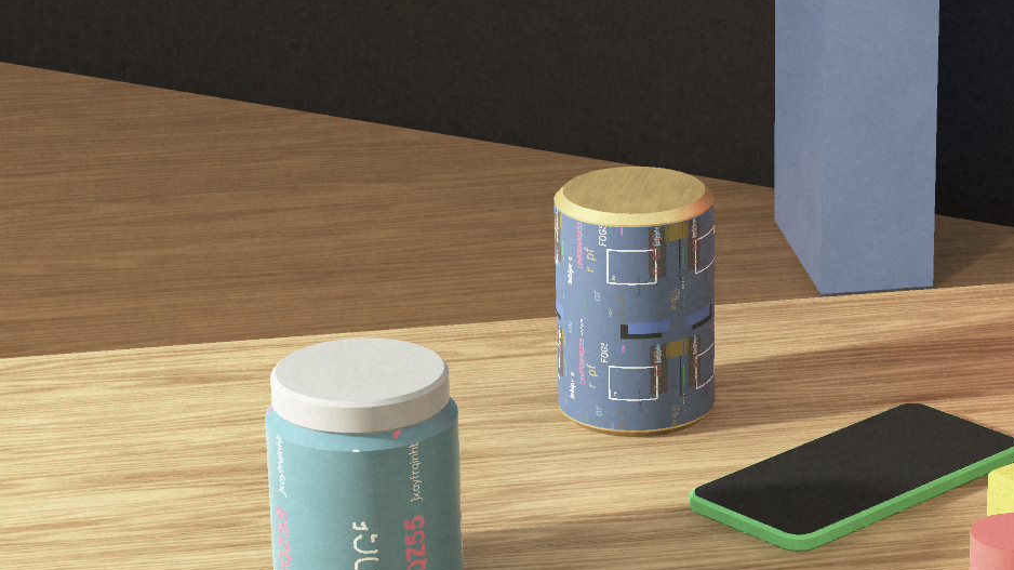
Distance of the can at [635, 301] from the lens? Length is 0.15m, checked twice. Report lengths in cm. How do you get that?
True size ~ 15.0 cm (your figure)
Opposite edges: (634, 167), (634, 436)
Size in pixels = 436 - 167 = 269 px
Focal length ~ 3740 px
Distance from the camera = focal length * true size / size in pixels = 3740 * 15.0 / 269 = 208.6 cm
